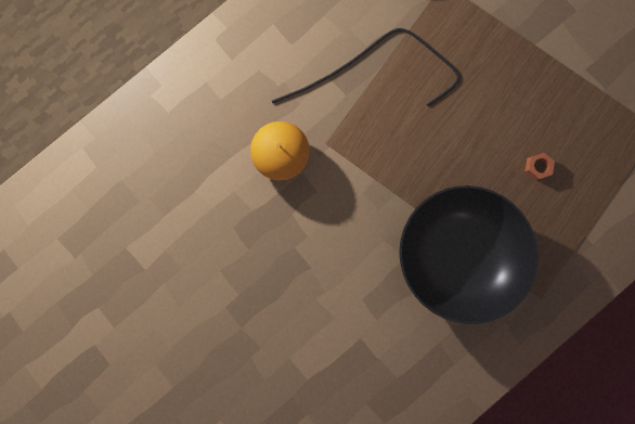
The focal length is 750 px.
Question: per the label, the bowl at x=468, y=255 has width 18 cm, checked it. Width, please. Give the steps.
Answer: True size ≈ 18.0 cm (your figure)
So the width is 18.0 cm.
